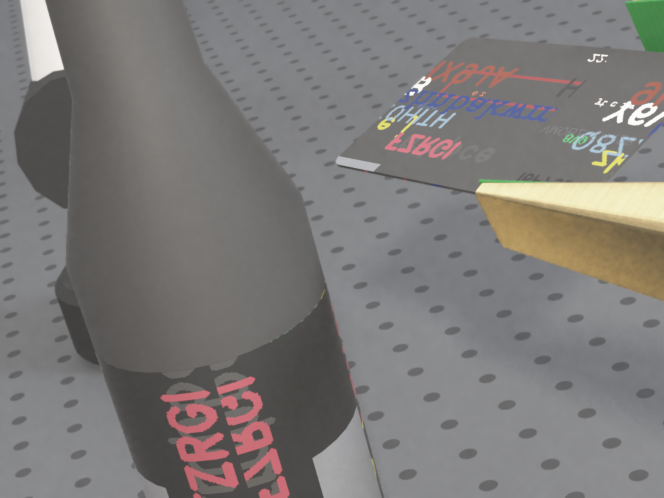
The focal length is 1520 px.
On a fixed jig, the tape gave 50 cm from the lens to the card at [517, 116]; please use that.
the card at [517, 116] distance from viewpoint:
50 cm
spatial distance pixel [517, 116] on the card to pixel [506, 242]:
6 cm
